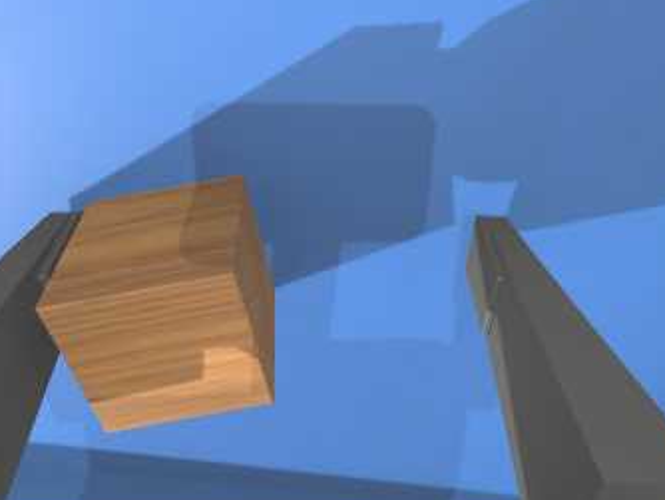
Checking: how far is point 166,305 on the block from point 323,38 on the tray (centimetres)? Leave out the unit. 5.9
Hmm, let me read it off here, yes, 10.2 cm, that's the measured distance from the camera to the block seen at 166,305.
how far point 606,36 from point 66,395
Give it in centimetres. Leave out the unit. 16.3
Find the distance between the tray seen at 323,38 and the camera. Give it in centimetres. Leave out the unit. 10.9
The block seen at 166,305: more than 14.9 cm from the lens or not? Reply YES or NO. NO
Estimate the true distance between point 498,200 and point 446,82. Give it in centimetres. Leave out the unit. 3.5
